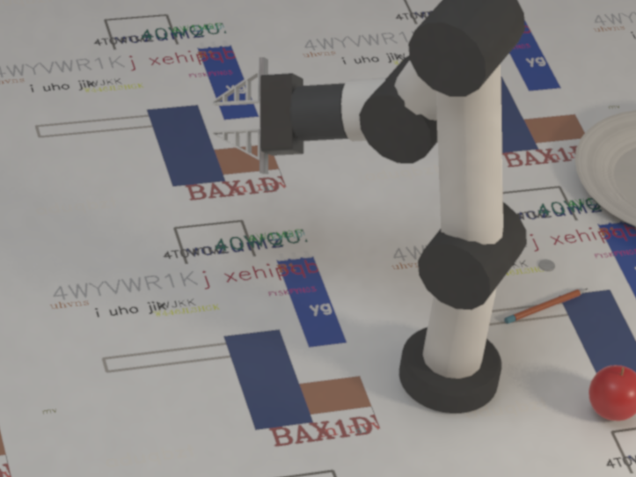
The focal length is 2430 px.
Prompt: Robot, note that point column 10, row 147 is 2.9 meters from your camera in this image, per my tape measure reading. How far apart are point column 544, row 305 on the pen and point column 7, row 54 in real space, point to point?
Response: 0.76 meters

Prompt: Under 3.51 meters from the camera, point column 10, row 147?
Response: yes

